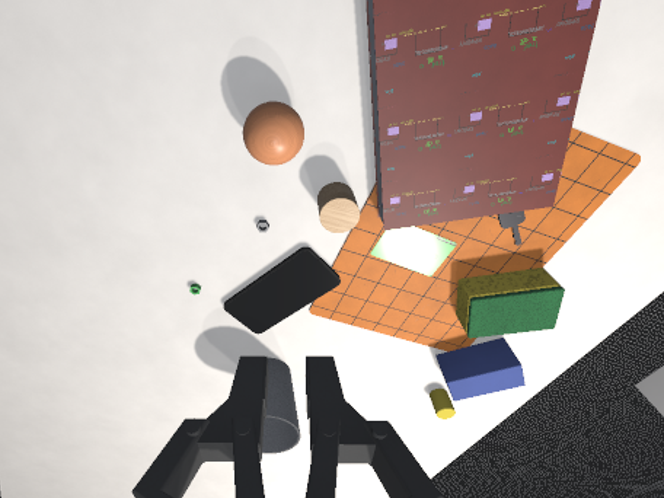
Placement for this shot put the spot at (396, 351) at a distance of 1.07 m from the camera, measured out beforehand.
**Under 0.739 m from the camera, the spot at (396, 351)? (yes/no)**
no

